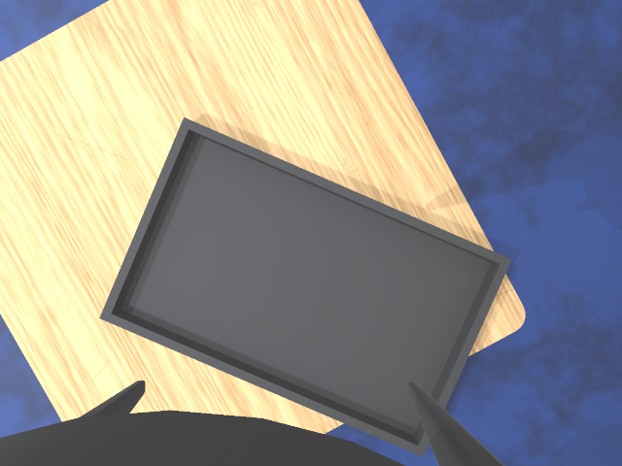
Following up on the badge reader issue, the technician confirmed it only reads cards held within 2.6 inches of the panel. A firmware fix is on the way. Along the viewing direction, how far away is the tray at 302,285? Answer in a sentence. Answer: That's 9.9 inches.
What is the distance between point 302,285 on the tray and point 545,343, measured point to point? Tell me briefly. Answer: Estimated: 6.9 inches.
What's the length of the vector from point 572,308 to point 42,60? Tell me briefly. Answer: ~16 inches
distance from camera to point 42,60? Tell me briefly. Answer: 9.9 inches from the camera.
